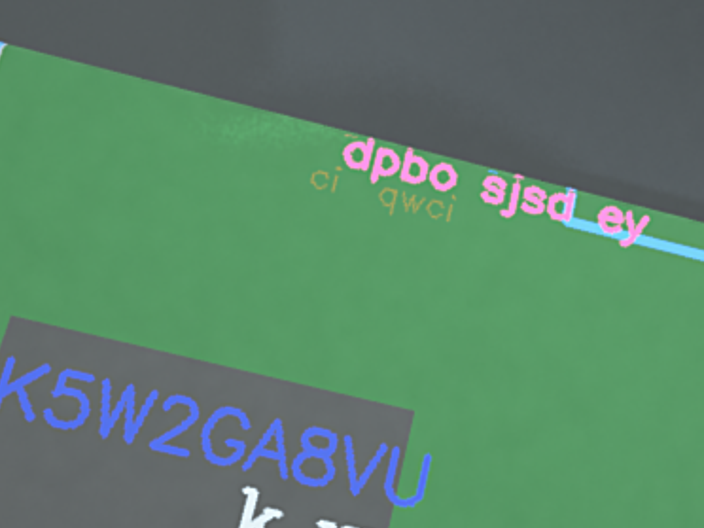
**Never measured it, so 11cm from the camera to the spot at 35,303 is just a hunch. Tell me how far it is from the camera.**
approximately 11.2cm

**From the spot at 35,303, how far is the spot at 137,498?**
approximately 2.2cm

